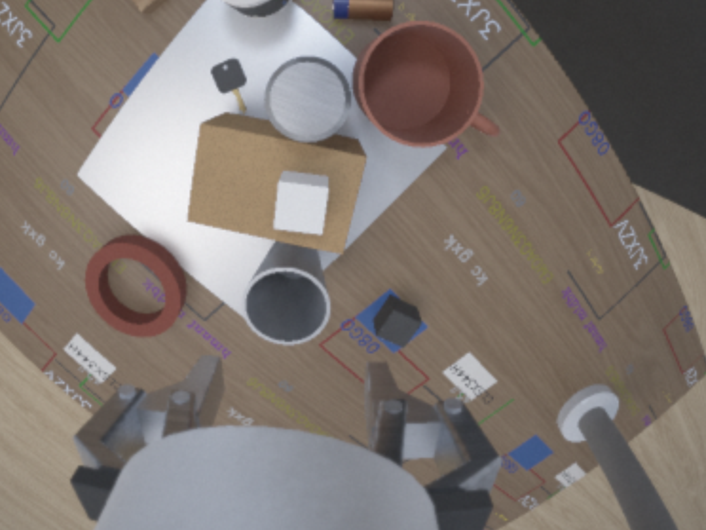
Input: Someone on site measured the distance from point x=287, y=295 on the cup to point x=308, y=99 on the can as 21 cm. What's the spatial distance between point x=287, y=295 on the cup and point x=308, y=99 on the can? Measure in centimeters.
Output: 21
